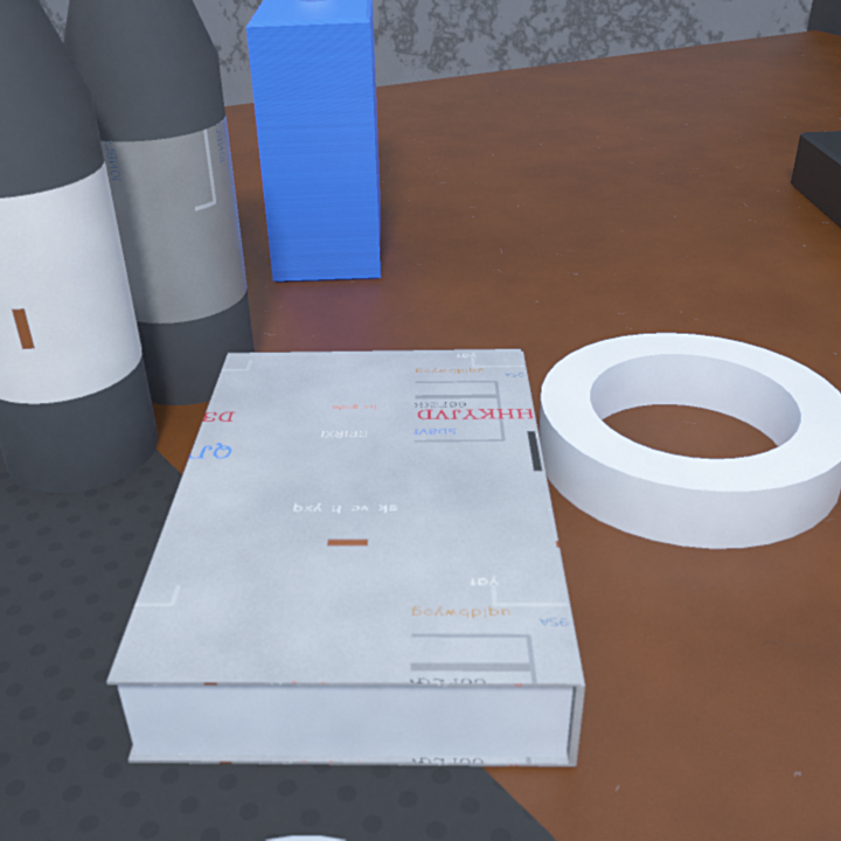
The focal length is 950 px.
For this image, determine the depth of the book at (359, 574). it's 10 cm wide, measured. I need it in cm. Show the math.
Actual size ~ 10.0 cm (from the question)
Endpoints: (153, 557), (560, 557)
Apparent size = 560 - 153 = 407 px
Depth = focal length * actual size / apparent size = 950 * 10.0 / 407 = 23.3 cm
